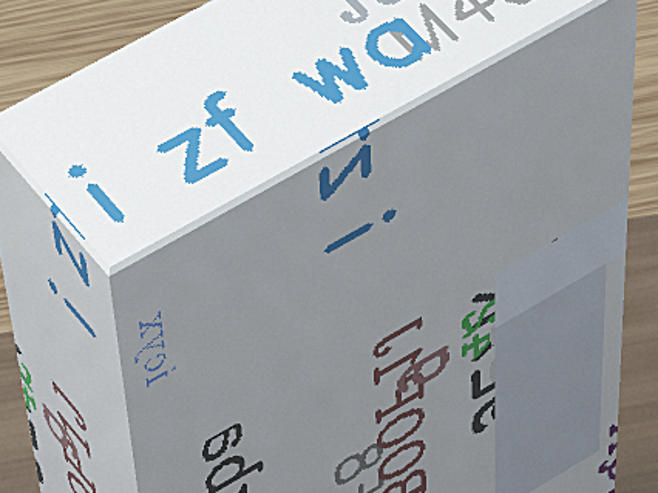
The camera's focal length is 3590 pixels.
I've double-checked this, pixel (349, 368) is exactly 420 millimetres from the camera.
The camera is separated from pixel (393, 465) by 440 millimetres.
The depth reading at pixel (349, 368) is 420 millimetres.
